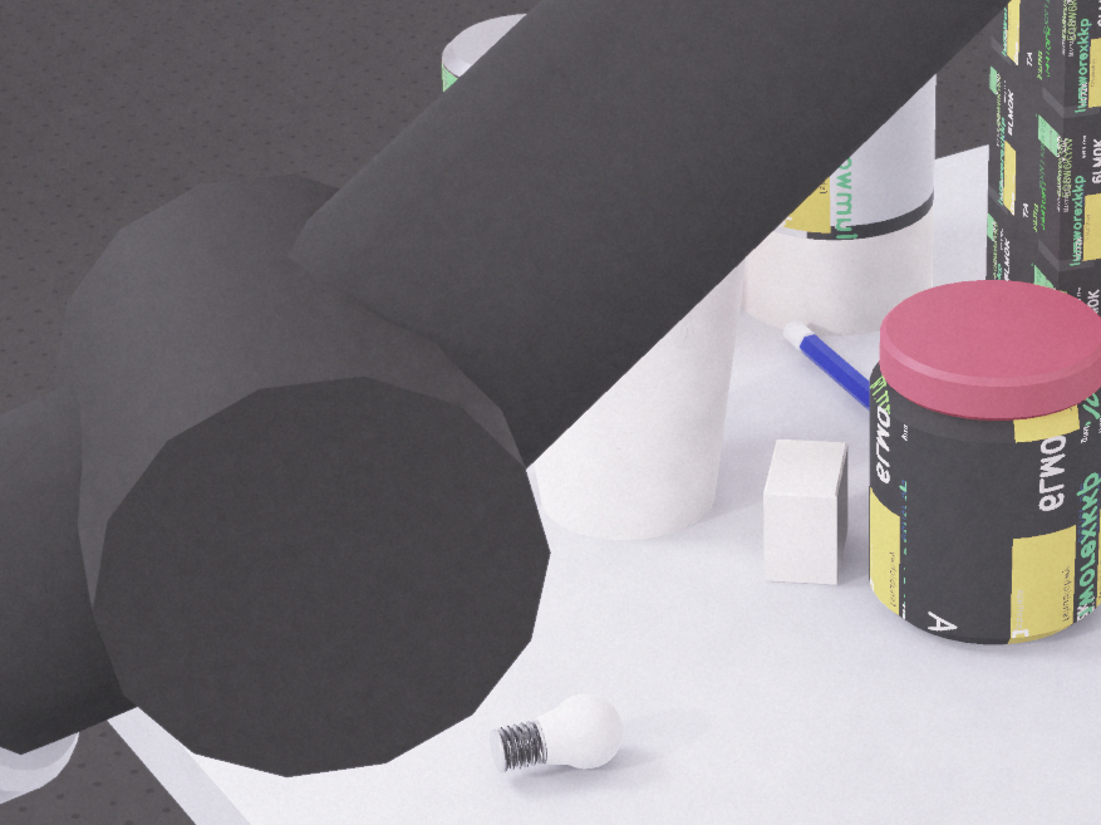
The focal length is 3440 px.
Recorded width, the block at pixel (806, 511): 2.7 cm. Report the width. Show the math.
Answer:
Physical size = 2.7 cm (as stated)
There's nothing to calculate: the width is 2.7 cm.
